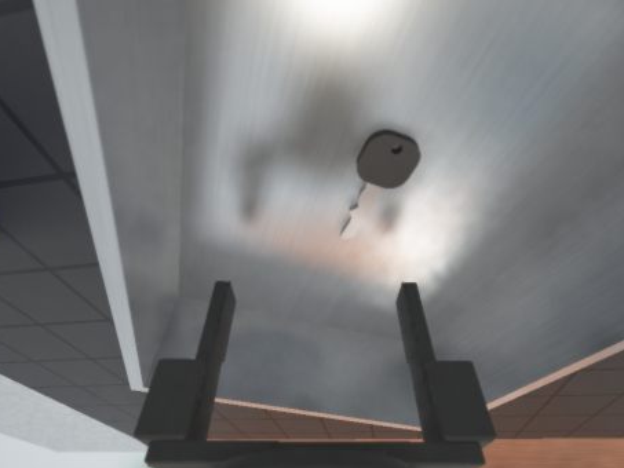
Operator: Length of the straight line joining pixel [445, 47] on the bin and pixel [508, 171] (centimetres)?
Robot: 5.5 cm
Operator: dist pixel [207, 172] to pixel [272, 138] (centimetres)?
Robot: 3.1 cm
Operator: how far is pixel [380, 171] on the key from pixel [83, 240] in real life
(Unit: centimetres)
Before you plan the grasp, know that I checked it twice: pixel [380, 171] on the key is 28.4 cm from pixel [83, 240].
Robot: 28.4 cm
